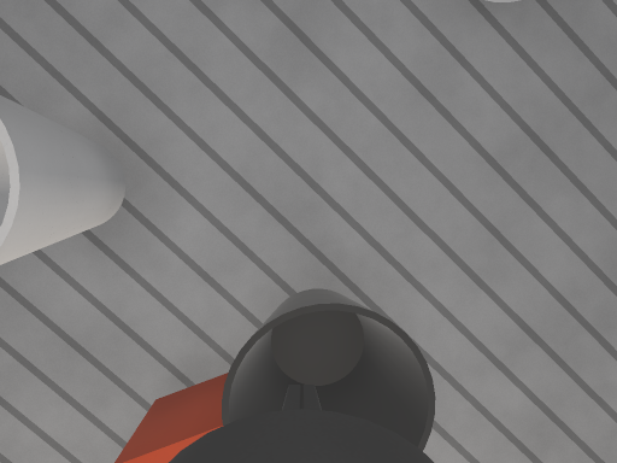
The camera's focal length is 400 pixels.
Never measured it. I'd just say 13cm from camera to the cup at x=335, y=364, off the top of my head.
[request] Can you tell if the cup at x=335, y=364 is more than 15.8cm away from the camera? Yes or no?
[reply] yes
